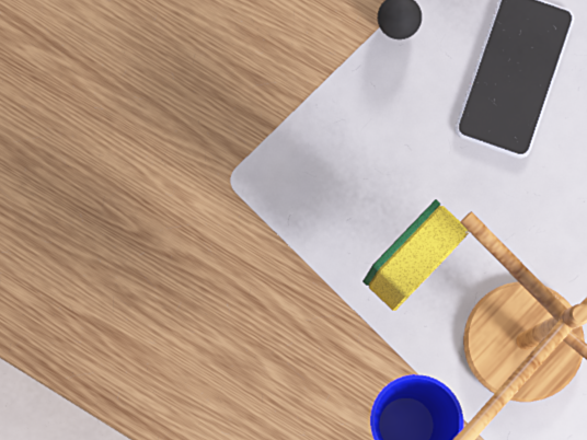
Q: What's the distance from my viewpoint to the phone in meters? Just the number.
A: 1.49
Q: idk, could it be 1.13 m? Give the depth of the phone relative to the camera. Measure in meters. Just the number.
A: 1.49
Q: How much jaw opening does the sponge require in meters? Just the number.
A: 0.04
